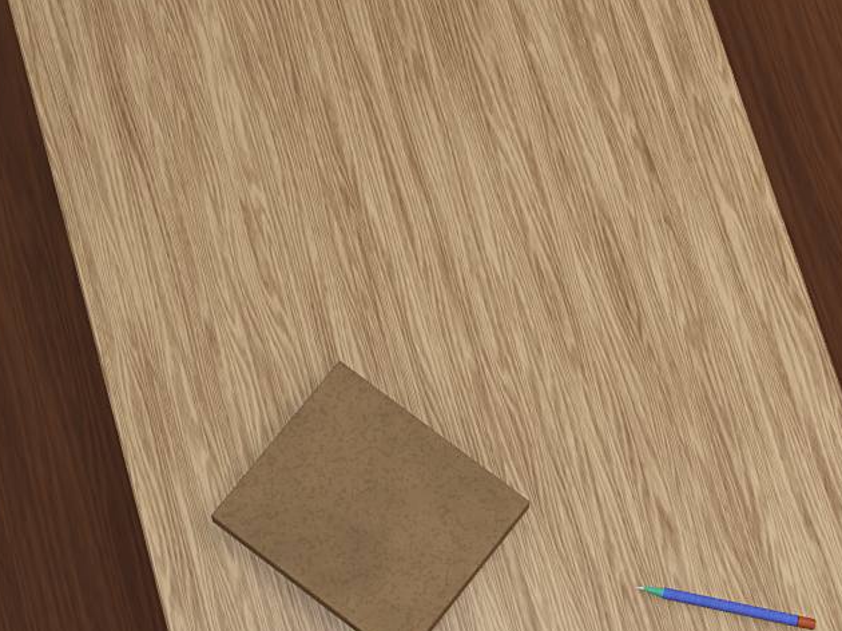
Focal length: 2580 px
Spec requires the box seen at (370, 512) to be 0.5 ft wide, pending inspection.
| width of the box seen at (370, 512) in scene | 0.7 ft |
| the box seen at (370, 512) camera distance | 6.9 ft |
